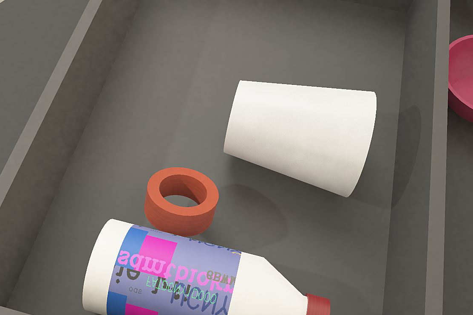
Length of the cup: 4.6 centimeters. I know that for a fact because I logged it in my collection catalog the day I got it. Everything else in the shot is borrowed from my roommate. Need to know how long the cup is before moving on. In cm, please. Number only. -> 4.6
